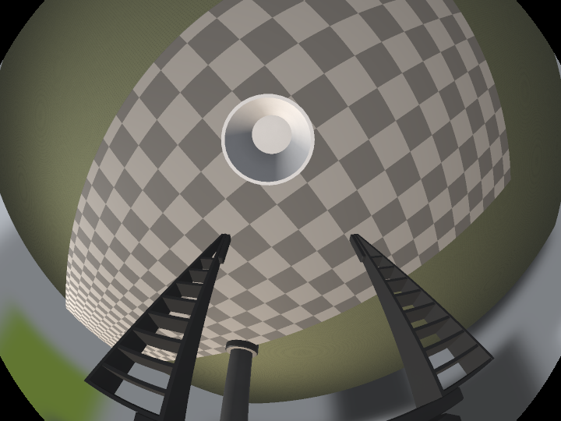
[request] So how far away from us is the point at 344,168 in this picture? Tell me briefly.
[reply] The z-distance from the camera to the point at 344,168 is 23.8 centimeters.
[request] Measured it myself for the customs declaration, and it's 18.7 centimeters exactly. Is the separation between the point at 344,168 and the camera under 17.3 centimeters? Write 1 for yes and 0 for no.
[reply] 0
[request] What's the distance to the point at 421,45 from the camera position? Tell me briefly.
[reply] The point at 421,45 sits 12 centimeters from the camera.
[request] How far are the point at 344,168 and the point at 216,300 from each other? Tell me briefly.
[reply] A string stretched from the point at 344,168 to the point at 216,300 would measure 26.1 centimeters.
